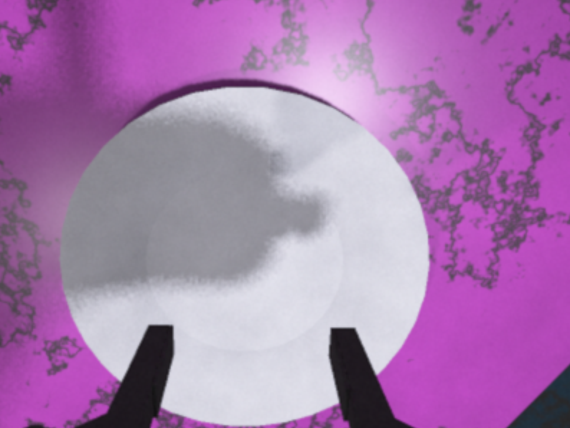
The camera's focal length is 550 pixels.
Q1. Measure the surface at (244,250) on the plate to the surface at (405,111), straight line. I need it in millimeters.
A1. Approx. 90 mm

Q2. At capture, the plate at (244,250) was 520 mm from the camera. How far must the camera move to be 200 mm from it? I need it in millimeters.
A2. 320 mm

